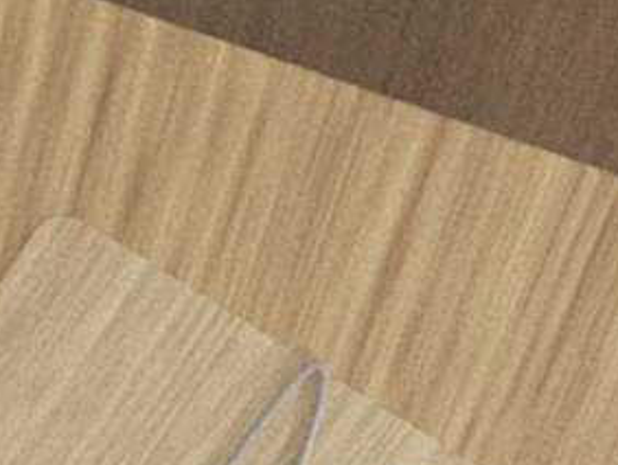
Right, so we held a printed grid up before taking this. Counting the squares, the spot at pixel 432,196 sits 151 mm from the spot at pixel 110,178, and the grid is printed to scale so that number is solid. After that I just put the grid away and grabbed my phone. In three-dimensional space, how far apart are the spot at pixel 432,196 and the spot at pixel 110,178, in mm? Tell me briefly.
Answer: I'll go with the given 151 mm.
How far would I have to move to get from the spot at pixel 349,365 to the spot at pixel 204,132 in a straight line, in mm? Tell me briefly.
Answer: Straight line: 137 mm.
